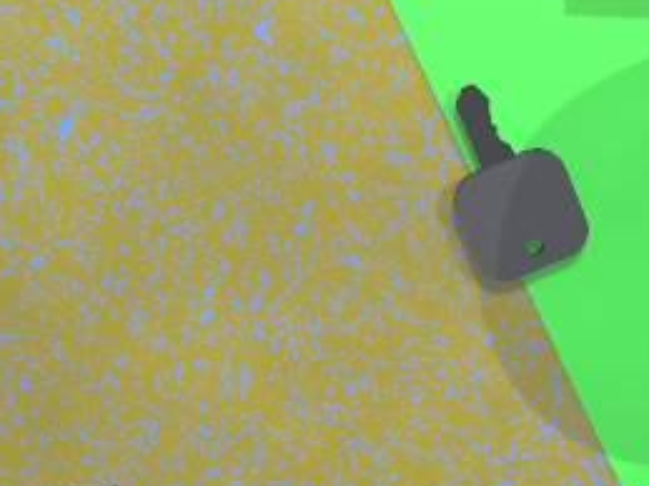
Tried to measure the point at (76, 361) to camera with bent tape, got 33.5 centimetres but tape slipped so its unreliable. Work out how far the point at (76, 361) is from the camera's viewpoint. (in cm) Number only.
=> 26.7
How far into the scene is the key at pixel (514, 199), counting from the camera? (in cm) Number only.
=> 25.1
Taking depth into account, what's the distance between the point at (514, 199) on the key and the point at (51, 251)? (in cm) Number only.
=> 11.1
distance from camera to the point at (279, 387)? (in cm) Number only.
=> 26.7
